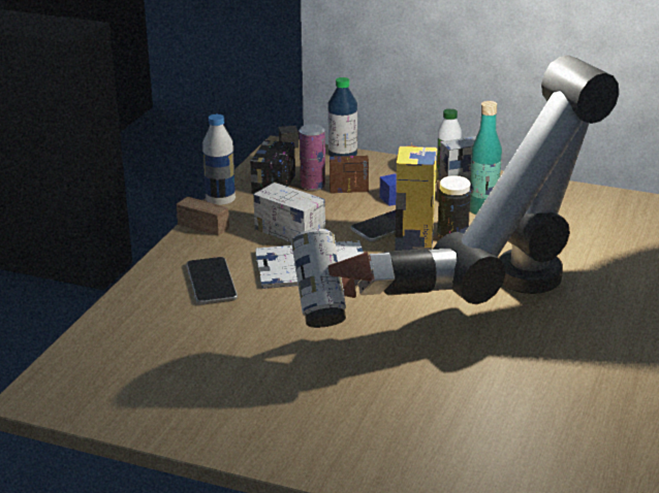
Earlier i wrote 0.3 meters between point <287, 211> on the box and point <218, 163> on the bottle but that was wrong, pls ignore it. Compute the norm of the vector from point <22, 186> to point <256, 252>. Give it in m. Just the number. 1.6
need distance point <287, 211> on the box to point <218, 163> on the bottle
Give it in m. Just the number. 0.2
